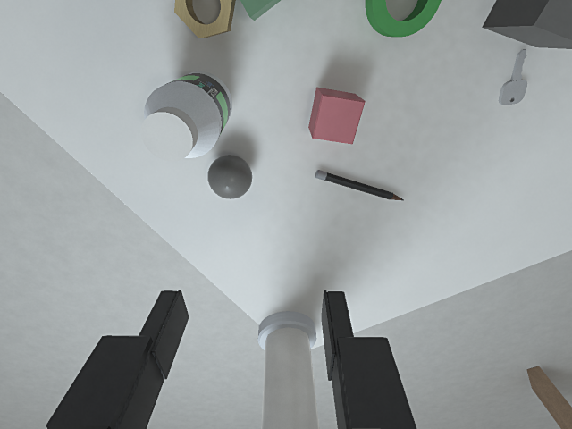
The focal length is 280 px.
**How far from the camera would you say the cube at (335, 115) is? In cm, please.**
23

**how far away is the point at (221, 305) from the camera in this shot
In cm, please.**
138.6

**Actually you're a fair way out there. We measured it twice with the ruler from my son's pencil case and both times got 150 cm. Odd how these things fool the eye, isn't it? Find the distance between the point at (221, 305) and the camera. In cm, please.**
150

